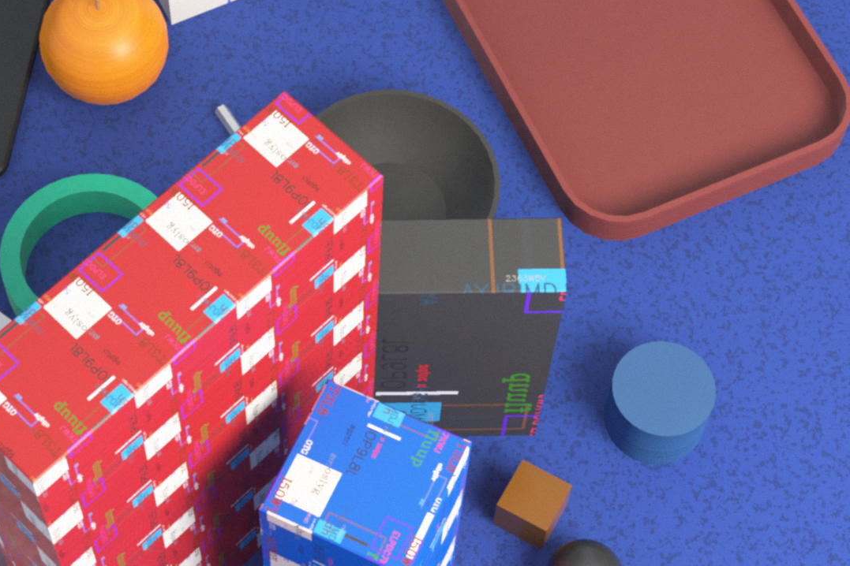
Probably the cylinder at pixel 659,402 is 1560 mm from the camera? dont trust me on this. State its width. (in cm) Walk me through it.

Depth ≈ 110.4 cm
Opposite edges: (611, 383), (706, 421)
Size in the image = √((706 - 611)² + (421 - 383)²) = 102 px
Focal length ≈ 2150 px
Physical size = depth · size in the image / focal length = 110.4 · 102 / 2150 = 5.2 cm
